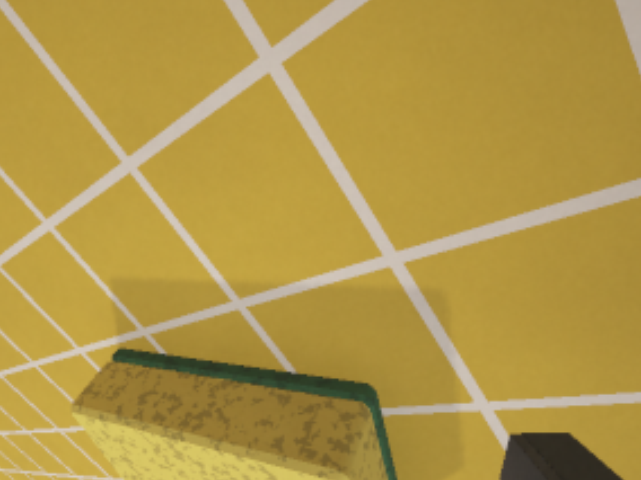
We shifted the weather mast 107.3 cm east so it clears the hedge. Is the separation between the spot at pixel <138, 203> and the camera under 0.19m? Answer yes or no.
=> yes
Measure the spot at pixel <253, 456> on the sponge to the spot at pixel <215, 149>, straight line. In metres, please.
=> 0.081m
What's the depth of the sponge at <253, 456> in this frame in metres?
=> 0.125m
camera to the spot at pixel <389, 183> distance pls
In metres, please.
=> 0.101m
